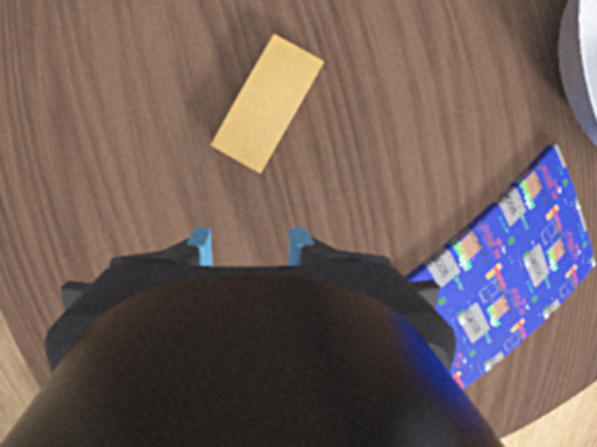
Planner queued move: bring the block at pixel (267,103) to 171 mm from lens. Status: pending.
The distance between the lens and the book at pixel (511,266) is 282 mm.
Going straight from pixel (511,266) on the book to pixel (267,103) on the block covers 255 mm.
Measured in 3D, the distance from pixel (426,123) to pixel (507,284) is 168 mm.
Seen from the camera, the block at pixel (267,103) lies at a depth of 222 mm.
